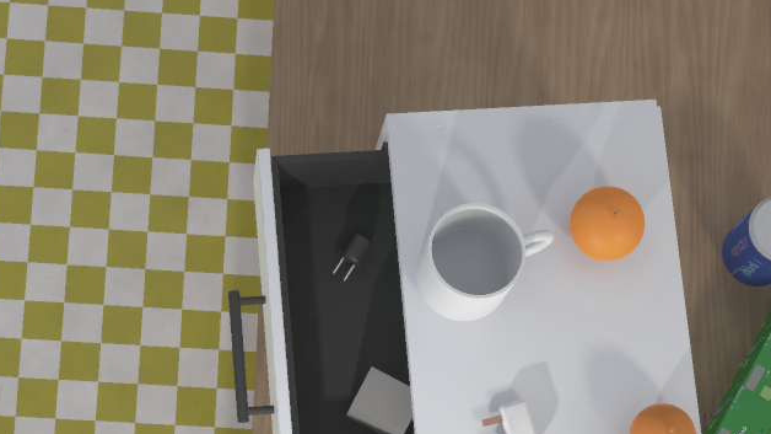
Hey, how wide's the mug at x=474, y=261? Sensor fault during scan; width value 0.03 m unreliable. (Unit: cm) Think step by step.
Distance from the camera ≈ 171.0 cm
Opposite edges: (431, 306), (508, 215)
Size in pixels = √((508 - 431)² + (306 - 215)²) = 119 px
Focal length ≈ 1880 px
Actual size = distance from the camera · size in pixels / focal length = 171.0 · 119 / 1880 = 10.8 cm
